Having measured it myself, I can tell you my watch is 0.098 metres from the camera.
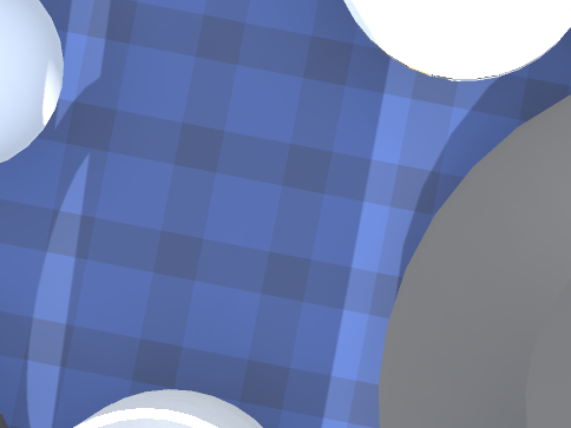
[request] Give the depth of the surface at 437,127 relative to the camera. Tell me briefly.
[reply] The depth of the surface at 437,127 is 1.288 metres.
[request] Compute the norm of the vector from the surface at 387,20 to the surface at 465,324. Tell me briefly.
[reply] The Euclidean distance from the surface at 387,20 to the surface at 465,324 measures 0.103 metres.
